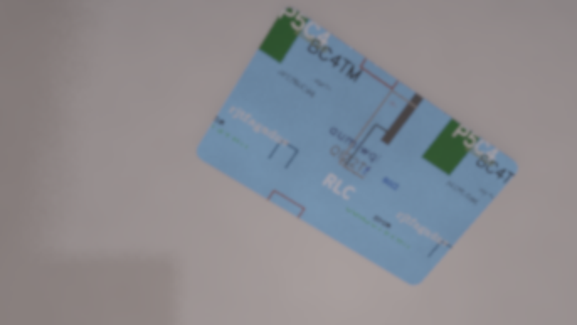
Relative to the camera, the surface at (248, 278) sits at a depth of 8.3 in.
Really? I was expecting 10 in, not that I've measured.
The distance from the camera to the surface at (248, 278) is 8.3 in.
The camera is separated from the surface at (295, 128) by 7.4 in.
